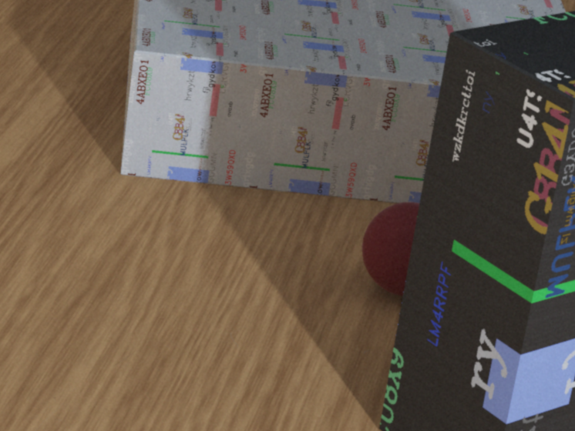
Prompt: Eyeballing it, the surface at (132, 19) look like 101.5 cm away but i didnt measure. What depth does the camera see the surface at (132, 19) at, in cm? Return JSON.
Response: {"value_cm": 115.8}

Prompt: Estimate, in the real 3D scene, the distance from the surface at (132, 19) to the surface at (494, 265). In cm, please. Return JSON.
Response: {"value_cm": 45.6}

